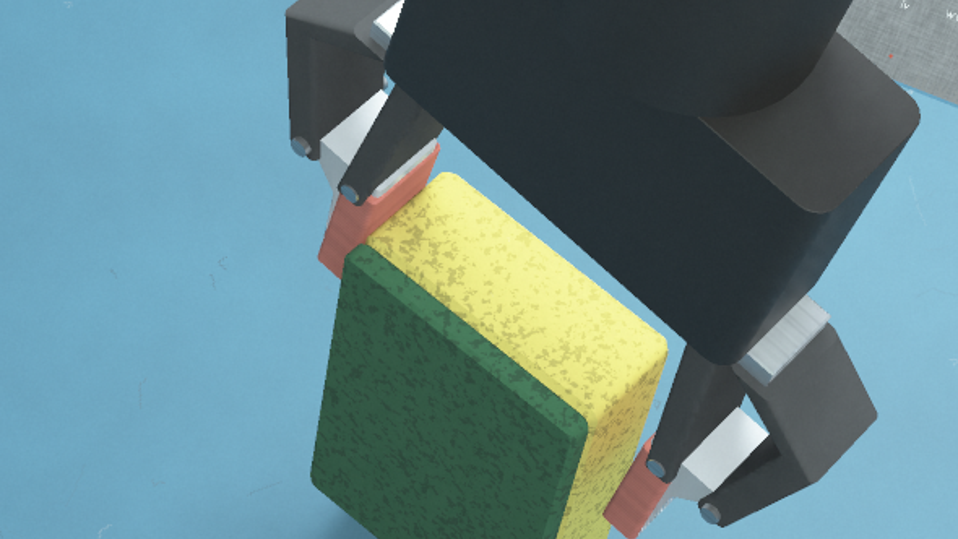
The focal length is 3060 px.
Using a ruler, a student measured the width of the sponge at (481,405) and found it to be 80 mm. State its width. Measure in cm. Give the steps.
True span ~ 8.0 cm (from the question)
Answer: 8.0 cm
